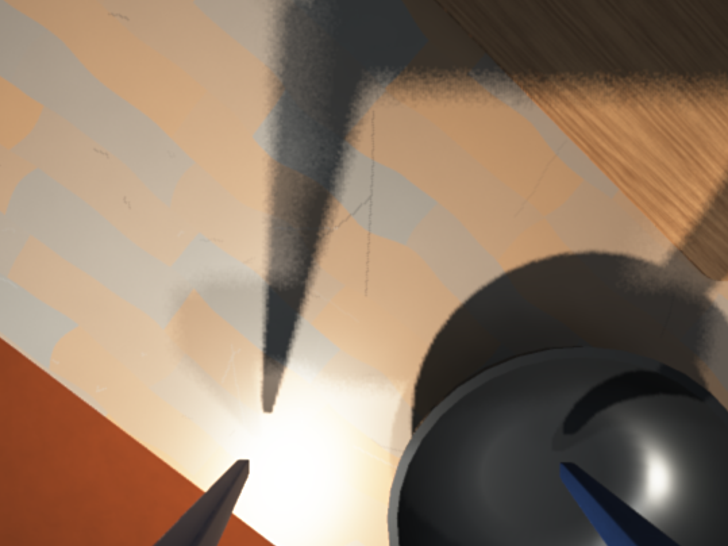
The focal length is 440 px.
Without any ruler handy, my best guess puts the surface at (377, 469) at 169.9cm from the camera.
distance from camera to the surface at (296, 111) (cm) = 14.3
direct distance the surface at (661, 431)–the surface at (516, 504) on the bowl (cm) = 5.5
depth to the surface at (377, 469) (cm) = 16.2
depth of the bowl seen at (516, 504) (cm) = 15.8
